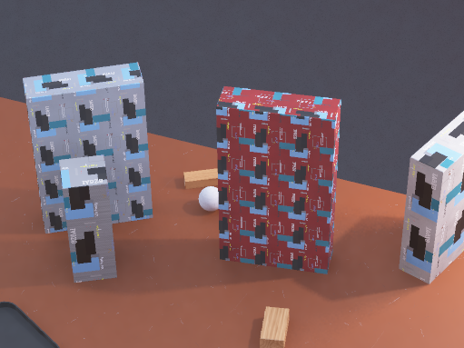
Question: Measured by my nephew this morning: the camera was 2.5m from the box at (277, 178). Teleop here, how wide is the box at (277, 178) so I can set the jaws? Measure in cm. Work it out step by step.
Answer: Distance from the camera = 250.0 cm (given)
Edges: (218, 177), (335, 183)
Size in pixels = √((335 − 218)² + (183 − 177)²) = 117 px
Focal length ≈ 1380 px
Real size = distance from the camera × size in pixels ÷ focal length = 250.0 × 117 ÷ 1380 = 21.2 cm
